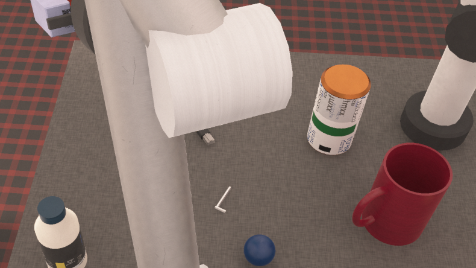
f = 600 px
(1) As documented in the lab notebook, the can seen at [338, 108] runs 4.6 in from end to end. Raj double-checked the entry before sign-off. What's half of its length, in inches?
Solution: 2.3 in
